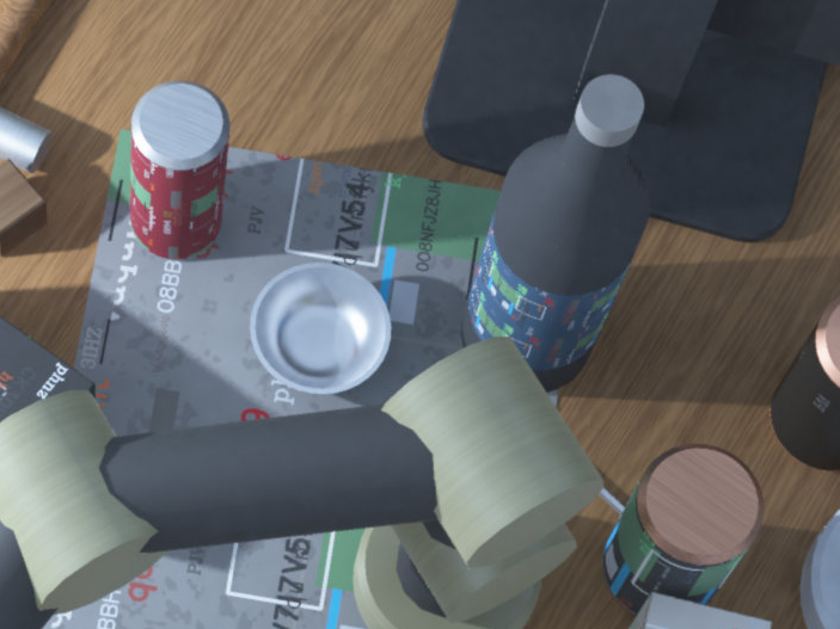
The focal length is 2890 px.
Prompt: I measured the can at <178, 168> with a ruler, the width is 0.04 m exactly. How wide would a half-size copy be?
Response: 0.02 m.

